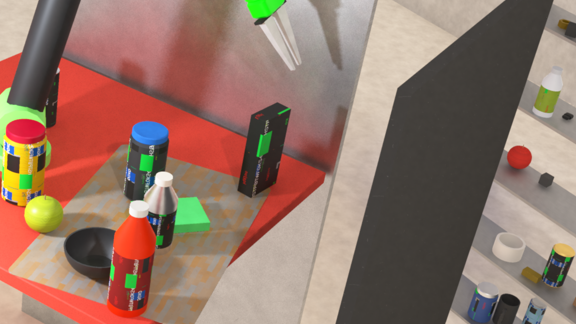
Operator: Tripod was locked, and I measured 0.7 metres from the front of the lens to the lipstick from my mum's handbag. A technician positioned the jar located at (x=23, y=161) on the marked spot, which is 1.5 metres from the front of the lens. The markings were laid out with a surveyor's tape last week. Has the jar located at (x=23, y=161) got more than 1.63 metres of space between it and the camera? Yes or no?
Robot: no
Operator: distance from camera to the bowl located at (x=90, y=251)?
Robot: 1.47 metres
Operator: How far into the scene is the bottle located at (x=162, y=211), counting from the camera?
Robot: 1.46 metres
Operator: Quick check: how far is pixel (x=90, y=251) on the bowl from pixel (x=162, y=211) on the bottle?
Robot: 0.12 metres
